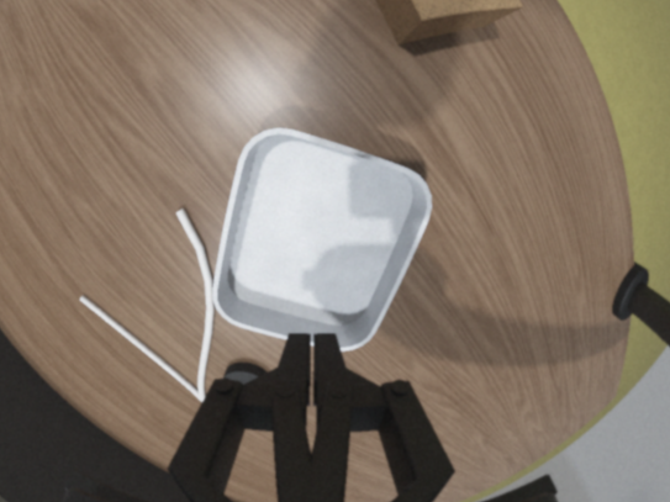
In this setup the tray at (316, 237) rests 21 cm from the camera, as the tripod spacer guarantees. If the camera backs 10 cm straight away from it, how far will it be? 31 cm.
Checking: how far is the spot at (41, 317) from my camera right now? 23.4 cm.
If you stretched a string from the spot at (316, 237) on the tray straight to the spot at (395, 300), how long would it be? 8.9 cm.
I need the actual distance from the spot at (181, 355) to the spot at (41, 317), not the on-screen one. 24 cm.
